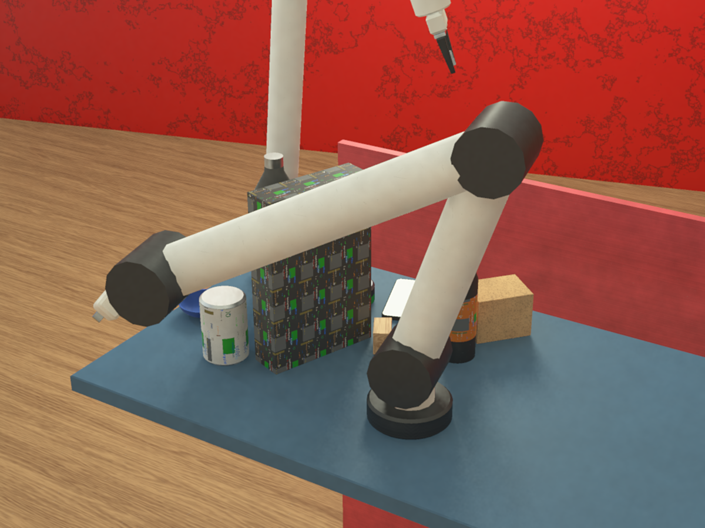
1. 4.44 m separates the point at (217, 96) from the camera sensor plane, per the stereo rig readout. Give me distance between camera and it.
It's 4.44 m, as stated.
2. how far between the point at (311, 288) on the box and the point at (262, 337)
0.09 m
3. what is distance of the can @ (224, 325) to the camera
1.55 m.
